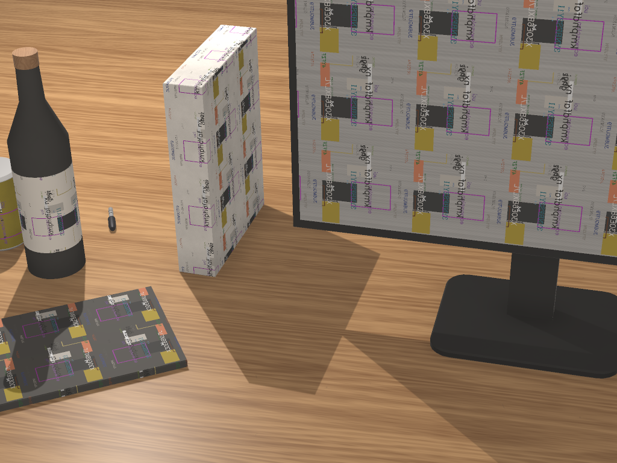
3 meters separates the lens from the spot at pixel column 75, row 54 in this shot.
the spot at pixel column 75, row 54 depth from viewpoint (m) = 3
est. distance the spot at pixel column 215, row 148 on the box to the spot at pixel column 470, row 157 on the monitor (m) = 0.45
